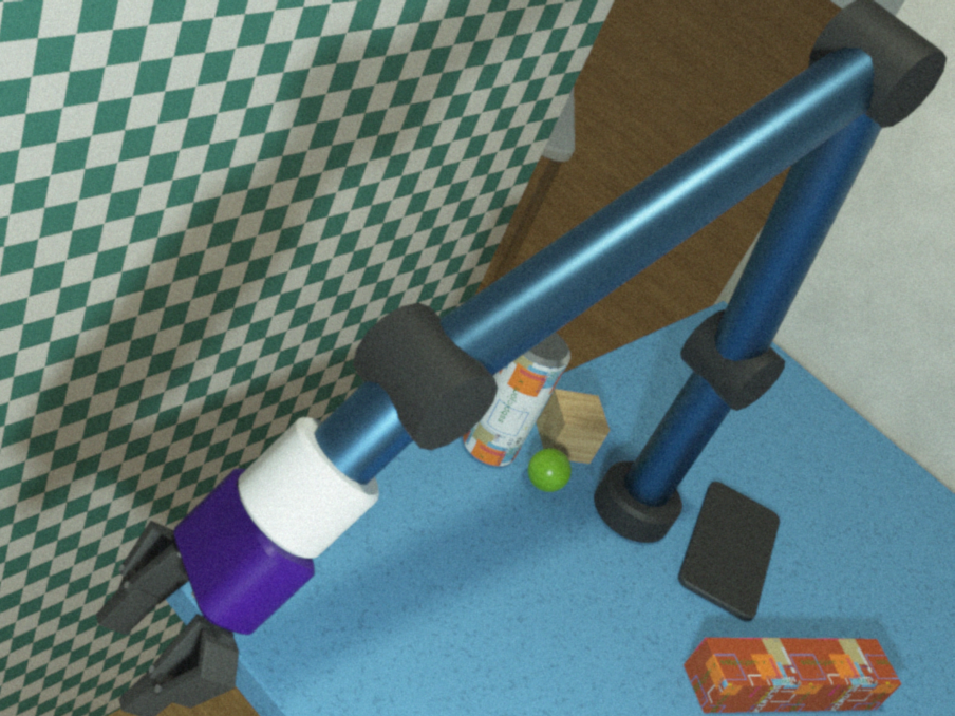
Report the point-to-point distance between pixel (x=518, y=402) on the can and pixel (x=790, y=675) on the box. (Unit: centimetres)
31.9 centimeters

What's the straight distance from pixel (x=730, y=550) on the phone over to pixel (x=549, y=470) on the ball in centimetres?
19.2 centimeters

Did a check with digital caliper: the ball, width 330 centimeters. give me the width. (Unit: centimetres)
That 330 centimeters doesn't fit this picture. I'd estimate 3.9 centimeters.

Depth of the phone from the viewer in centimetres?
121 centimeters

